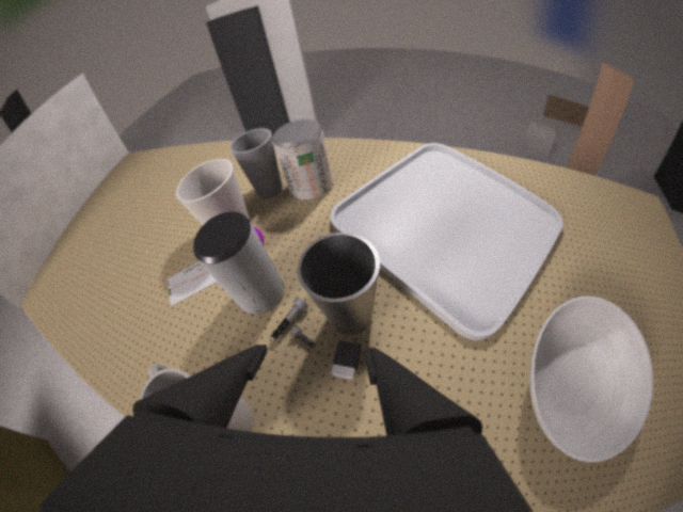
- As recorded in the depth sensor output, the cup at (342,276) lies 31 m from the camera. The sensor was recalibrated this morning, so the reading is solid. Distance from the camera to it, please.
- I think there's been a mix-up: it looks like 31 centimetres, not 31 m.
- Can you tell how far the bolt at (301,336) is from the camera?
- approximately 31 centimetres
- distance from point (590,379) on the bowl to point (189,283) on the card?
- approximately 55 centimetres
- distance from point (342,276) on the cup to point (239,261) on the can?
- approximately 11 centimetres
